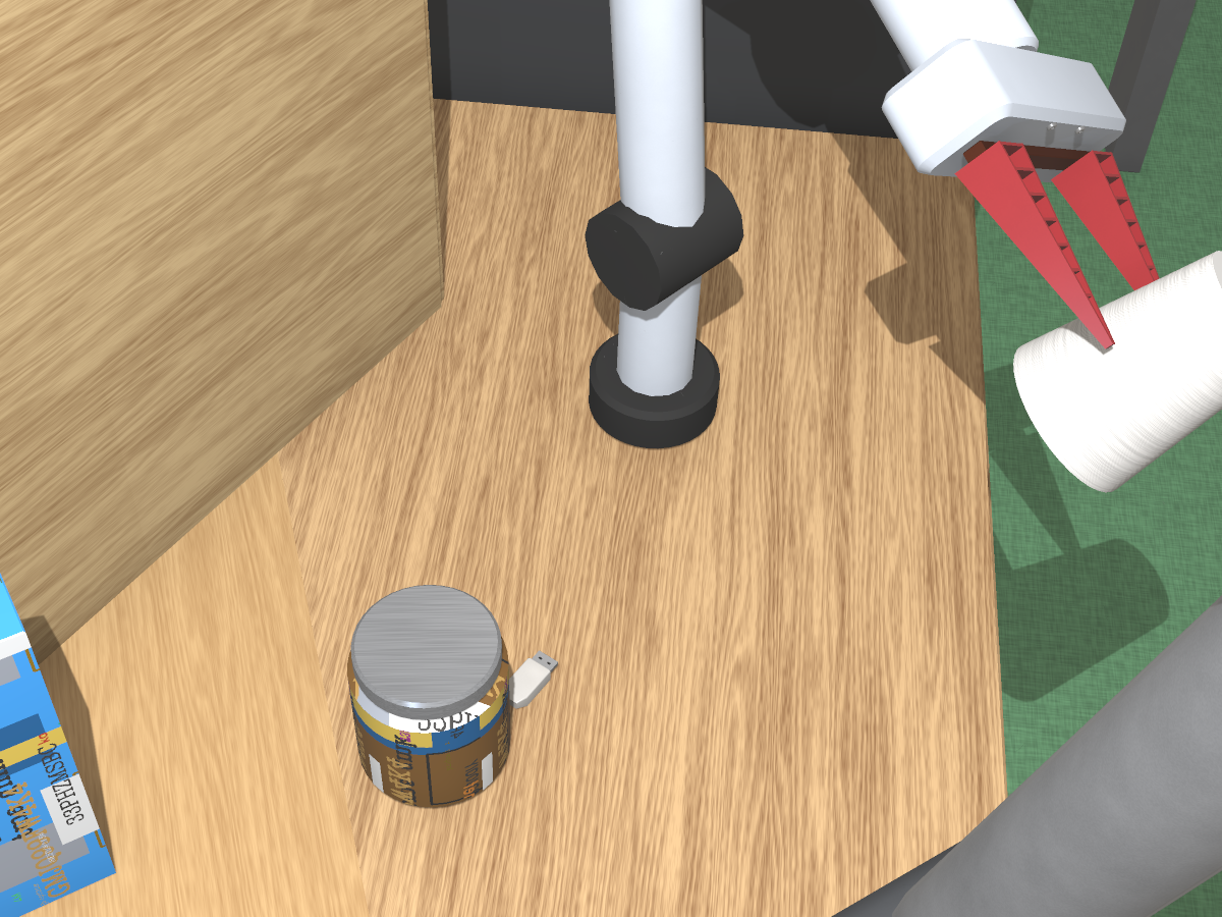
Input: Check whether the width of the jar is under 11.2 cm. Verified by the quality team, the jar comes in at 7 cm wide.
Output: yes
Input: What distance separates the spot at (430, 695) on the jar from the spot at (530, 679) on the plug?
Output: about 10.6 cm
